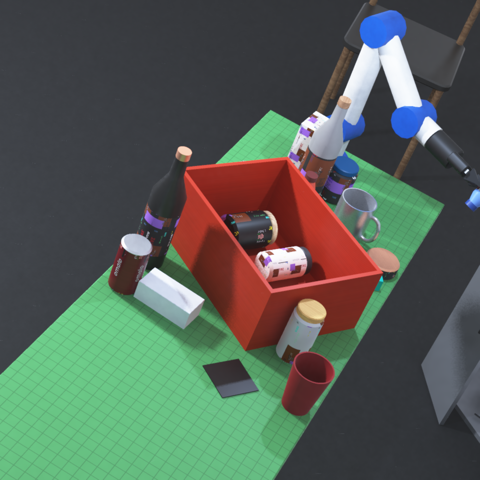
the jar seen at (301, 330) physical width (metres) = 0.07
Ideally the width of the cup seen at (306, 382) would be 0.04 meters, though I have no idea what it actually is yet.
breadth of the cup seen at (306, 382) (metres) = 0.08
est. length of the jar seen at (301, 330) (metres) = 0.15
